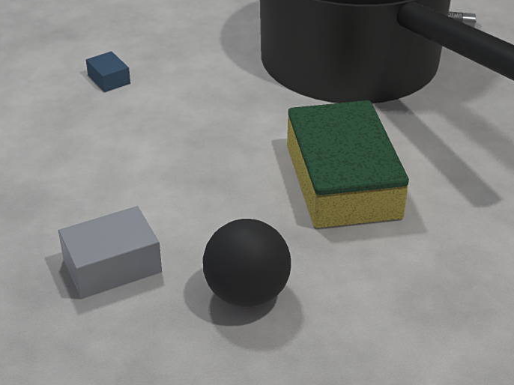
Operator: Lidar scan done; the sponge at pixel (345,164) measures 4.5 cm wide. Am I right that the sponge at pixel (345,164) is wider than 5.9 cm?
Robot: no
